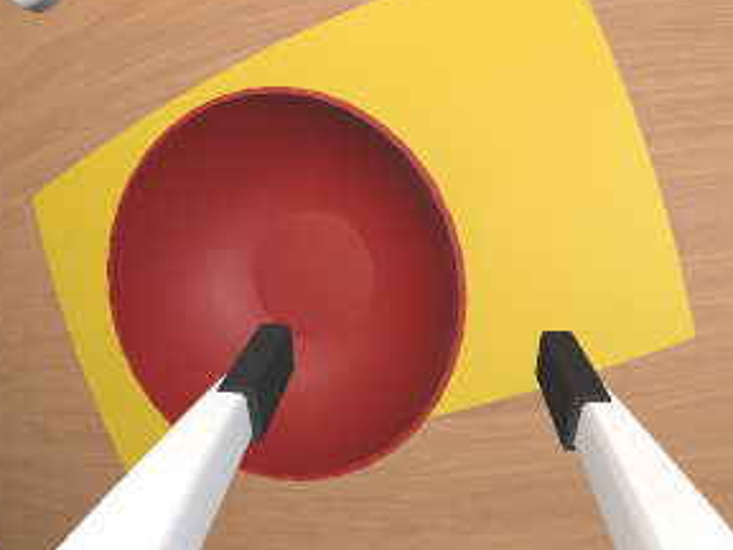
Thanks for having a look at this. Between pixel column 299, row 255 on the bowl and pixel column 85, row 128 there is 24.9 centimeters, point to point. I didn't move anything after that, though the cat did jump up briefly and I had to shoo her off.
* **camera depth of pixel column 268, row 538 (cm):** 40
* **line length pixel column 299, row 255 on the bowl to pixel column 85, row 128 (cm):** 24.9
